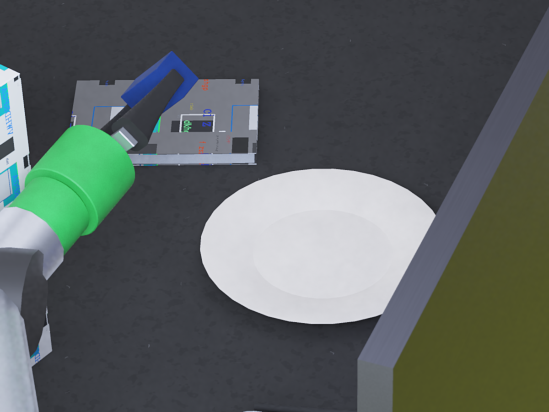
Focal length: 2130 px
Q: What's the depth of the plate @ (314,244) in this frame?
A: 6.3 feet.
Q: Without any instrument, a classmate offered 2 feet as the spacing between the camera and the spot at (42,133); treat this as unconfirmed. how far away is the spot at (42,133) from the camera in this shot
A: 6.8 feet.
